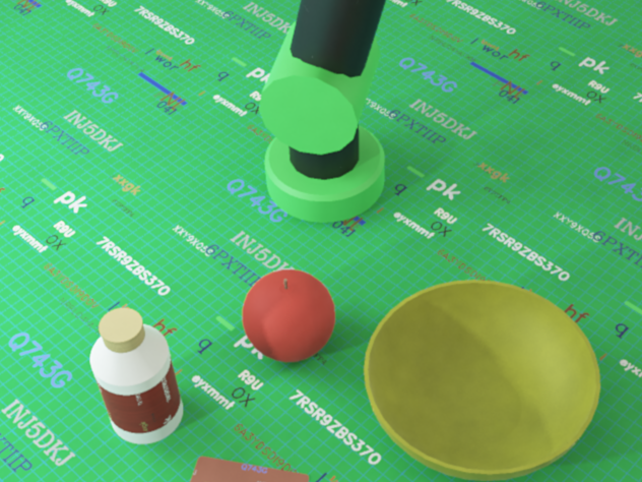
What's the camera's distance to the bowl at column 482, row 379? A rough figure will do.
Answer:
32 inches
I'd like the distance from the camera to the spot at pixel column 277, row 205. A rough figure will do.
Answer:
38 inches
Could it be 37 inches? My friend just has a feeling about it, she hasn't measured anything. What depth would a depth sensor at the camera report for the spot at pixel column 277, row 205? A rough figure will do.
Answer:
38 inches
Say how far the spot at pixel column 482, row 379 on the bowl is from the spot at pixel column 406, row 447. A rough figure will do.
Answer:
5 inches
